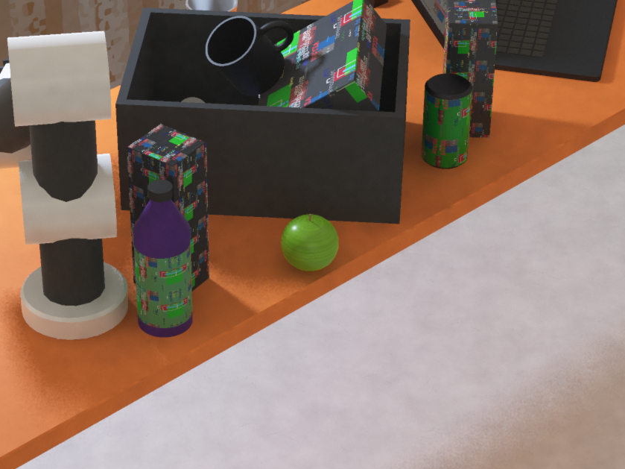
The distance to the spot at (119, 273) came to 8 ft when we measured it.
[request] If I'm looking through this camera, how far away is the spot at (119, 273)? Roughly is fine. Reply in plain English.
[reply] The range from the camera to the spot at (119, 273) is 8 ft.
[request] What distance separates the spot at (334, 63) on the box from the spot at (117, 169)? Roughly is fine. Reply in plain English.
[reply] As the crow flies, the spot at (334, 63) on the box to the spot at (117, 169) is 1 ft.
